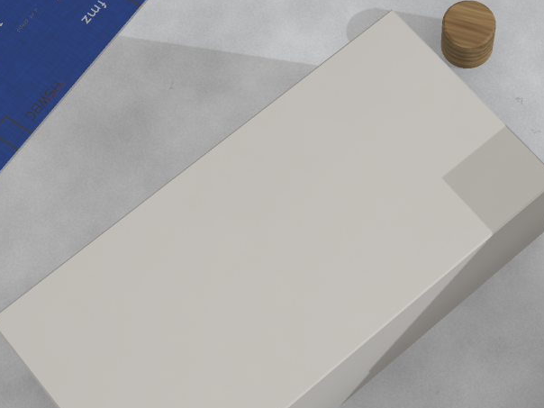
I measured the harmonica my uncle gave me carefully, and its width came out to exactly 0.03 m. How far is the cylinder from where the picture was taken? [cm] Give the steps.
True span ≈ 2.4 cm
Edges: (441, 31), (493, 36)
Apparent span = √((493 - 441)² + (36 - 31)²) = 52 px
Focal length ≈ 1390 px
Depth = focal length × true span / apparent span = 1390 × 2.4 / 52 = 64.2 cm
